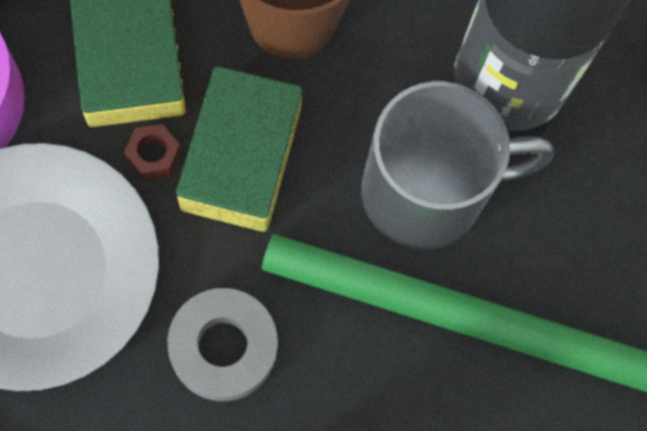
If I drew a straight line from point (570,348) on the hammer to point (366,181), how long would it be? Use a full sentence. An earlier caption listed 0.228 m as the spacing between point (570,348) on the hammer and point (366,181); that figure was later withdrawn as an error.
The Euclidean distance from point (570,348) on the hammer to point (366,181) measures 0.166 m.

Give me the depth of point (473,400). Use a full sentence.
In camera coordinates, point (473,400) has a depth of 0.735 m.

